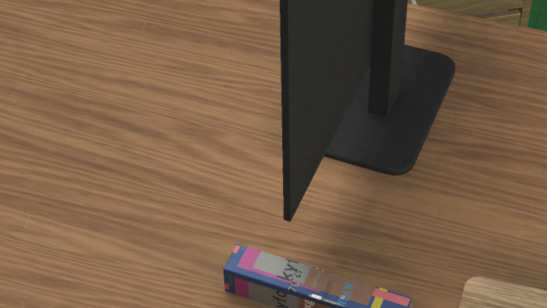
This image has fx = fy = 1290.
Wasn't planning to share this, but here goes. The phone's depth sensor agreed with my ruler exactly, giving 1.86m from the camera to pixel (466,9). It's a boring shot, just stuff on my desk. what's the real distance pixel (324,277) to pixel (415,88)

The distance from pixel (324,277) to pixel (415,88) is 0.3m.

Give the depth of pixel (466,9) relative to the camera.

The range from the camera to pixel (466,9) is 1.86m.

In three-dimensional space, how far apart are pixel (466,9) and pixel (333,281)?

From pixel (466,9) to pixel (333,281) it is 0.75m.

